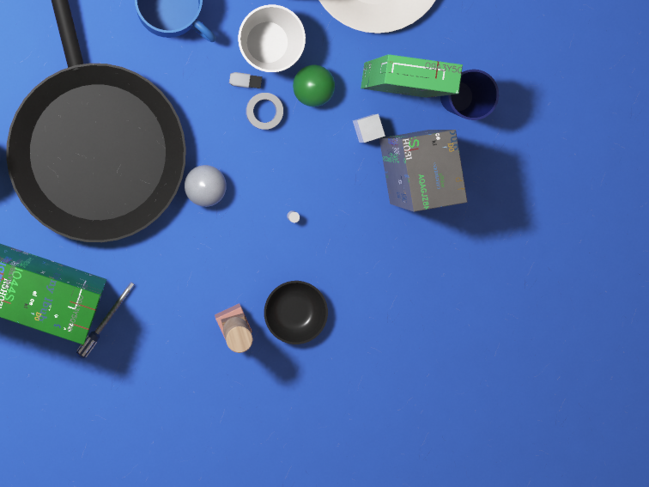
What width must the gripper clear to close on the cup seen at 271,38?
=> 0.3 feet.
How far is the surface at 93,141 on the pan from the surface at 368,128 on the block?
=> 1.2 feet.
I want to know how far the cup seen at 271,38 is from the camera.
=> 5.6 feet.
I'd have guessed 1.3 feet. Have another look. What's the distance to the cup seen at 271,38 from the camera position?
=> 5.6 feet.
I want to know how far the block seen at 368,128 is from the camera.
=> 5.5 feet.
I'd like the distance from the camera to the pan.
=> 5.6 feet.
